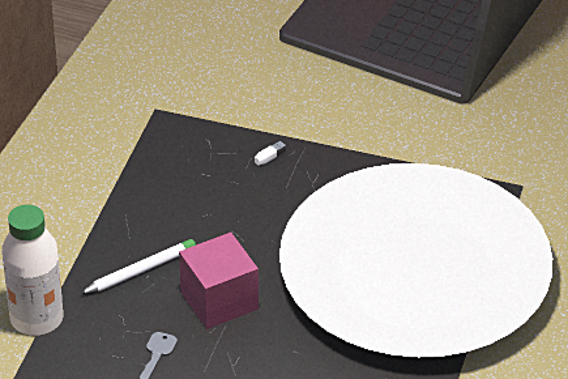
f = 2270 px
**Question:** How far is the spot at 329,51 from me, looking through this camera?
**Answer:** 7.3 ft

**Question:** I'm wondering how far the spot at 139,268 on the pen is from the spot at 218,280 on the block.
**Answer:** 0.3 ft

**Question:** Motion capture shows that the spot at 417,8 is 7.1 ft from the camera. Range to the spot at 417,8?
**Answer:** 7.1 ft

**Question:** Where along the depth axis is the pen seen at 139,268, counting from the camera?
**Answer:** 6.3 ft

